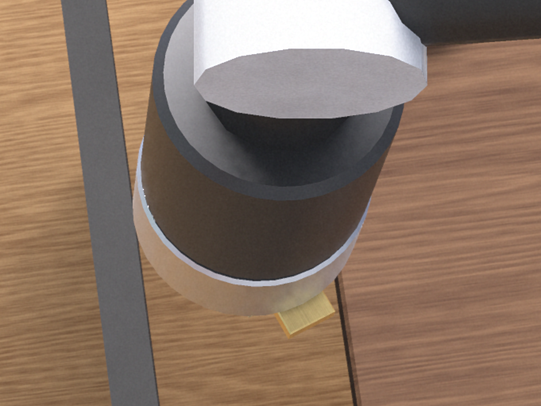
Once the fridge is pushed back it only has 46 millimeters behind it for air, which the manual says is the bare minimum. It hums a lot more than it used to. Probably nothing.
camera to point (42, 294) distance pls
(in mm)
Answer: Around 1851 millimeters.
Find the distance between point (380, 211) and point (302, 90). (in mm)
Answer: 589 millimeters or so.
